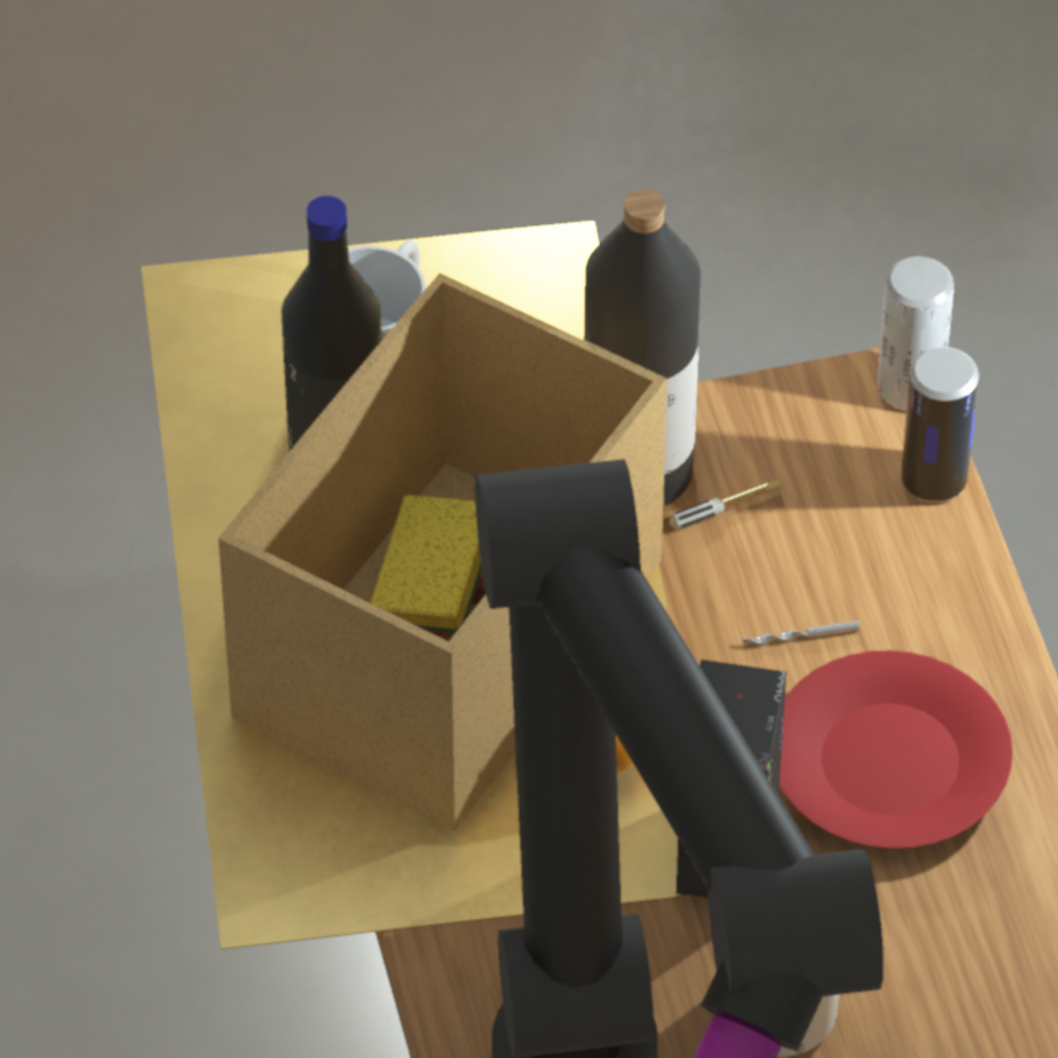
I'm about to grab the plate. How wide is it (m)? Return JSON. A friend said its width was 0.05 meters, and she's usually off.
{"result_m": 0.17}
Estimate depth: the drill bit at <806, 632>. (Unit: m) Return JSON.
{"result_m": 4.08}
